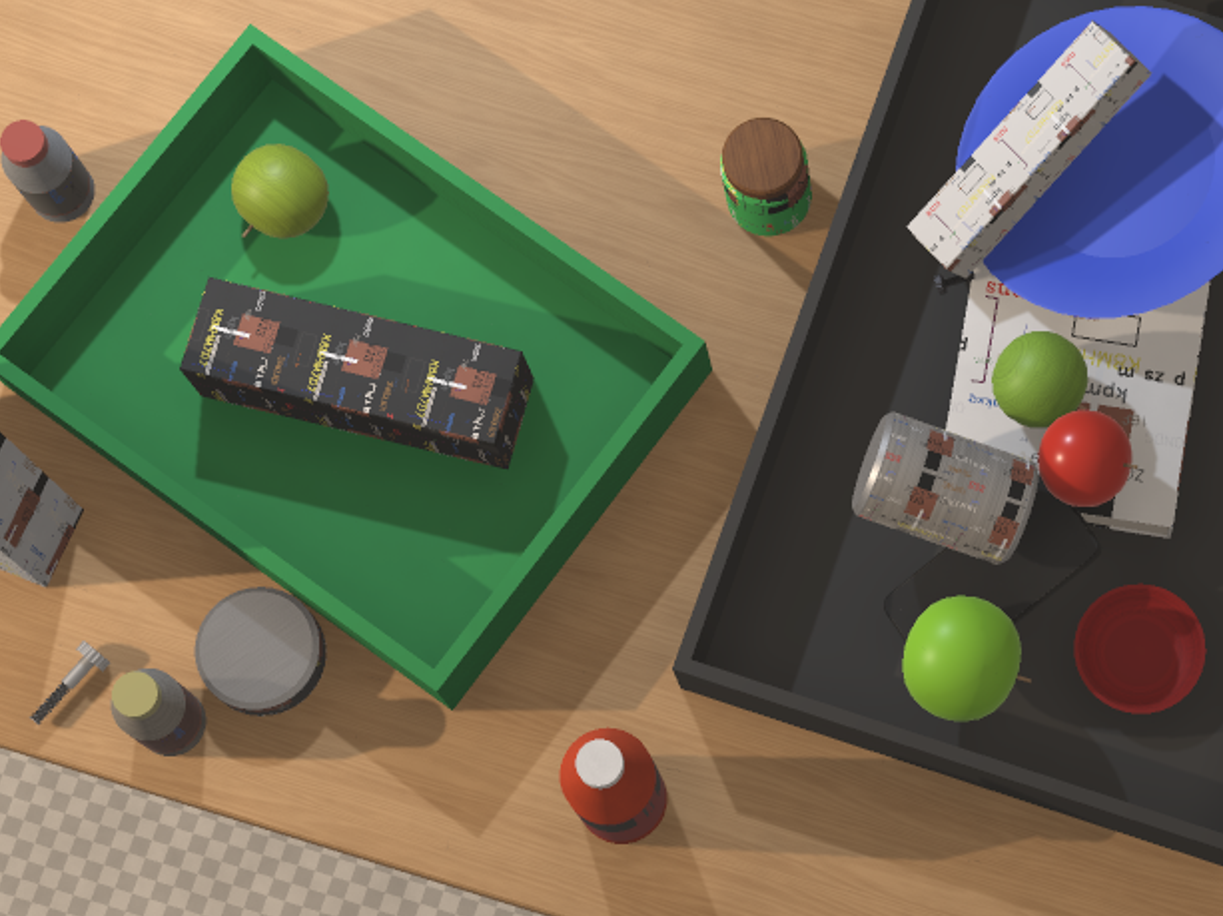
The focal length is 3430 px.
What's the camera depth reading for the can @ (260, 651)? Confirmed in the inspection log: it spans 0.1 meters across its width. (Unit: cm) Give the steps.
Real span ≈ 10.0 cm (as stated)
Edges: (215, 606), (307, 698)
Span in pixels = √((307 − 215)² + (698 − 606)²) = 130 px
Depth = focal length × real span ÷ span in pixels = 3430 × 10.0 ÷ 130 = 263.8 cm
